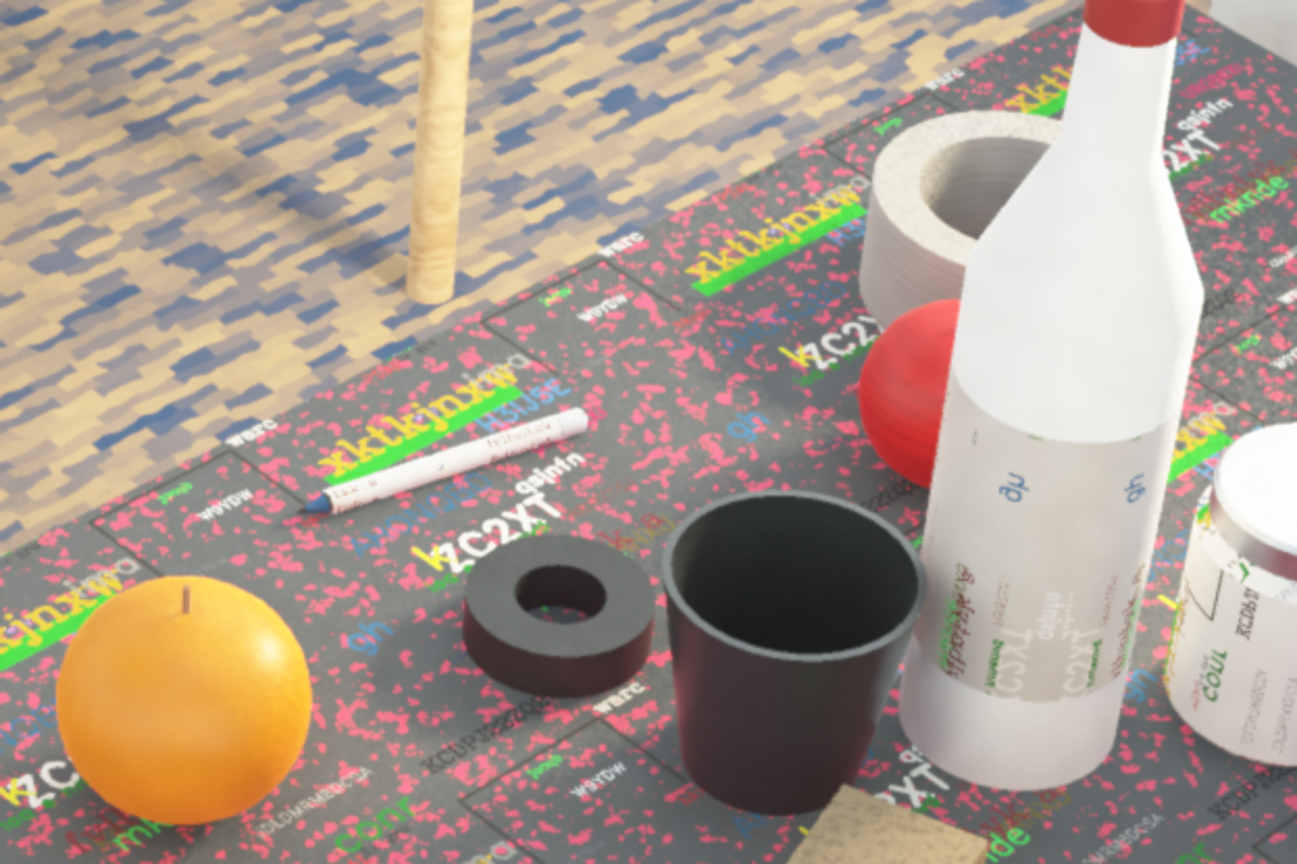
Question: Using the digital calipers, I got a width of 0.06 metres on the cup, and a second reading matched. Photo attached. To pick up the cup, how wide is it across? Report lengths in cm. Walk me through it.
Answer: True size ≈ 6.0 cm (given)
So the width is 6.0 cm.
